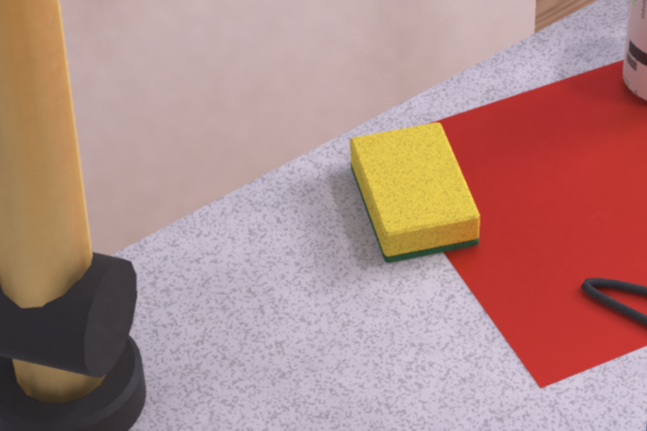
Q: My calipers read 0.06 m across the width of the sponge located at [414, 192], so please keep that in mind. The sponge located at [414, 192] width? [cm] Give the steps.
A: True size = 6.0 cm, as given
No estimate is needed, so the answer is 6.0 cm.
